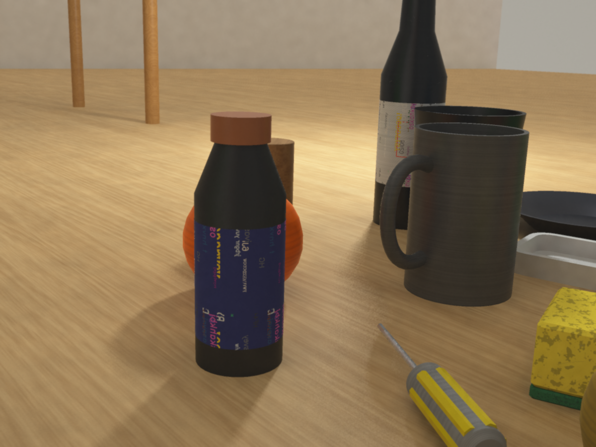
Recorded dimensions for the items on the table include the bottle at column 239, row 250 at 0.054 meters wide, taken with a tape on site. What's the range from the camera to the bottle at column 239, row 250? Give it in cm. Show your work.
Real size ≈ 5.4 cm (from the question)
Opposite edges: (194, 244), (285, 244)
Size in pixels = 285 − 194 = 91 px
Focal length ≈ 710 px
Distance = focal length × real size / size in pixels = 710 × 5.4 / 91 = 42.1 cm
